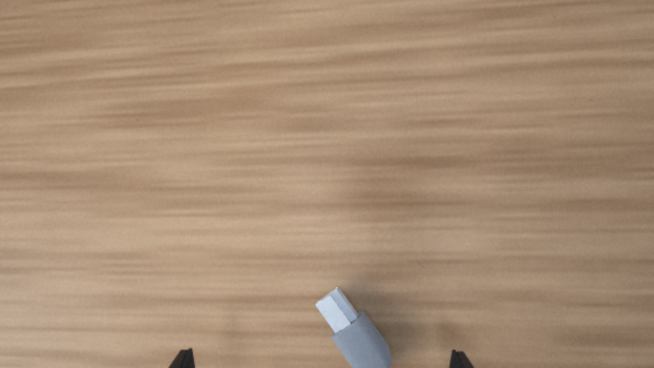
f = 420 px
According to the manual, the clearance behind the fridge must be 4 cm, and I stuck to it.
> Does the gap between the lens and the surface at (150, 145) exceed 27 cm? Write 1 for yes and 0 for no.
0
